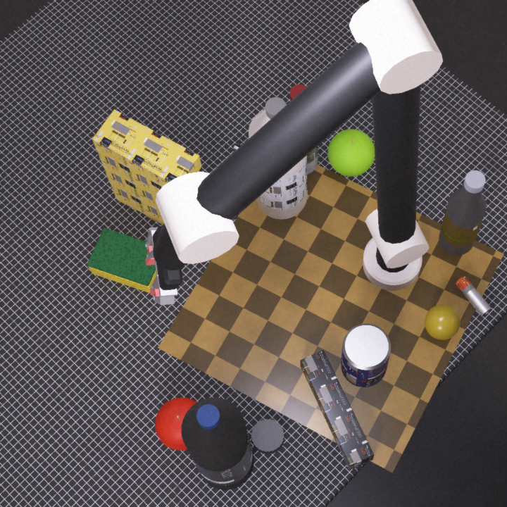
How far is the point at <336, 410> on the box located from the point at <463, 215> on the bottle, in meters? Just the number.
0.36

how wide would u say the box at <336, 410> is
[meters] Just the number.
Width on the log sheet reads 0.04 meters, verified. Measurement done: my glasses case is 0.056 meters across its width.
0.04

